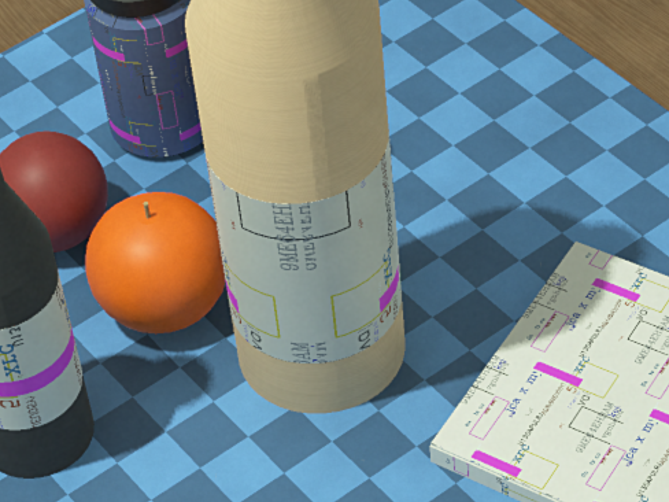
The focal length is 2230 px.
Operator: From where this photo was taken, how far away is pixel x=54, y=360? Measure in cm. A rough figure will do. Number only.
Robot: 108
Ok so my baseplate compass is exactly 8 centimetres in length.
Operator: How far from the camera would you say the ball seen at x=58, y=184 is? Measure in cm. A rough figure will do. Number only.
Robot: 119
